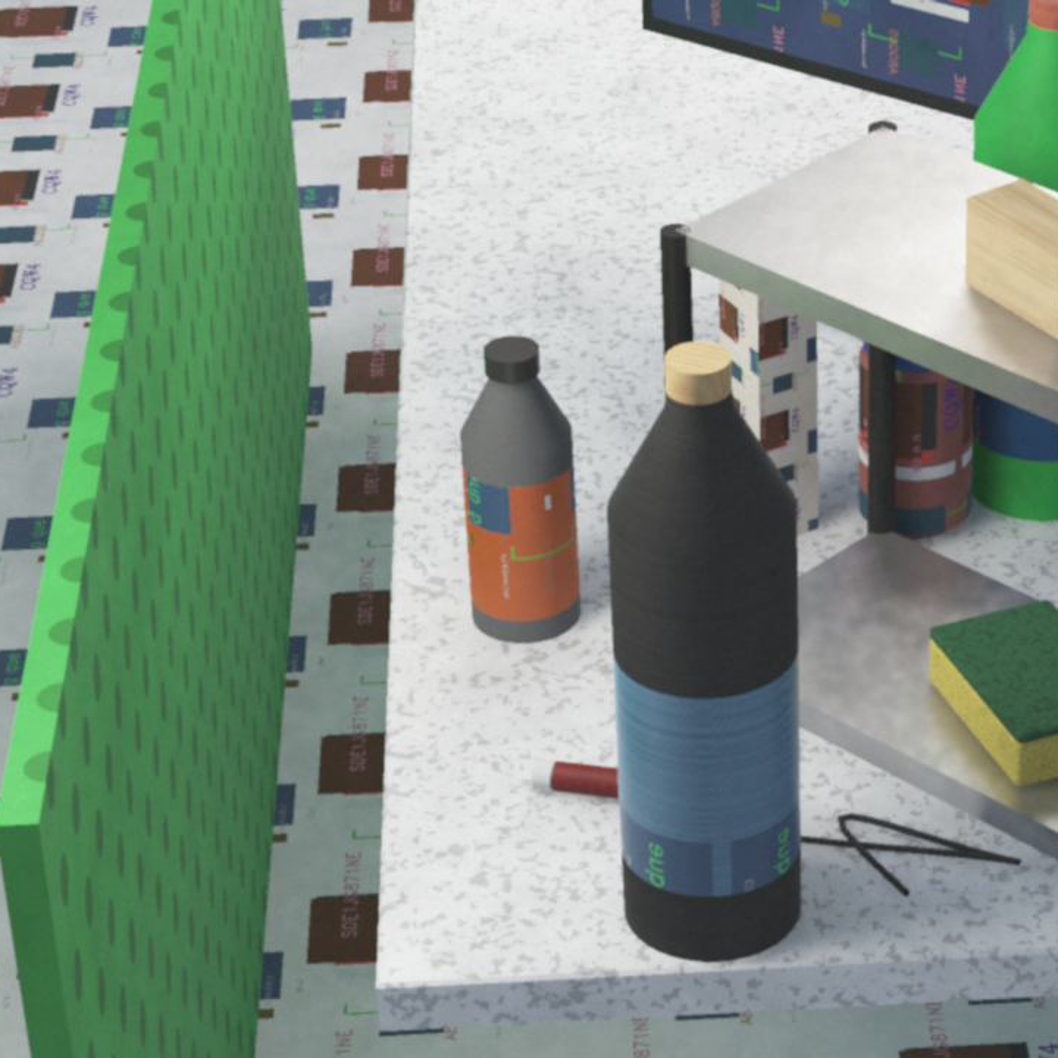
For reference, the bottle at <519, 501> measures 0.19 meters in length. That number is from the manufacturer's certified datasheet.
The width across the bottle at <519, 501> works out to 0.06 meters.
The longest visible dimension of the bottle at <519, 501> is 0.19 meters.
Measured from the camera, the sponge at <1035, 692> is 2.02 meters away.
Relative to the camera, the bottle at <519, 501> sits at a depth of 2.12 meters.
